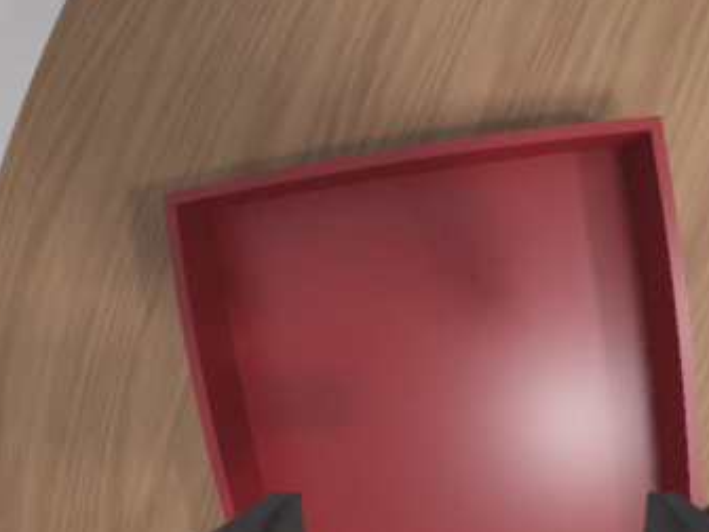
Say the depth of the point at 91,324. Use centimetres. 29 cm
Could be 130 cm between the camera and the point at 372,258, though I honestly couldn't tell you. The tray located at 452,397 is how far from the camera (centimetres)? 25.9 cm
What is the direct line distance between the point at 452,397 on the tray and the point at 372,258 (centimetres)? 6.8 cm
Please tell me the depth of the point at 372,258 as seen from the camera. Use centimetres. 26.3 cm
